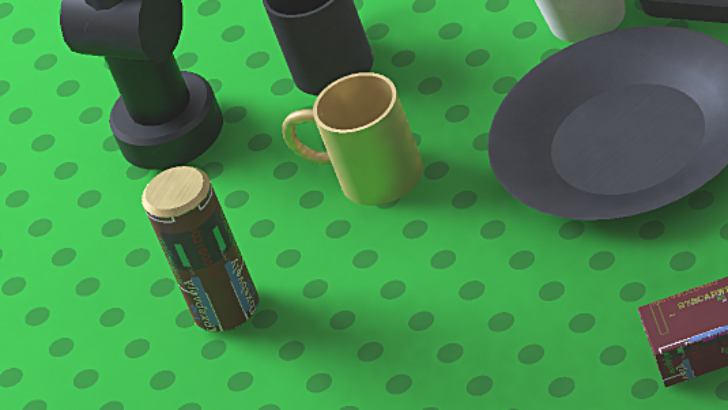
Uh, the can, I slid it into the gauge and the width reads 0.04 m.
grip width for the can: 0.04 m
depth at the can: 2.29 m
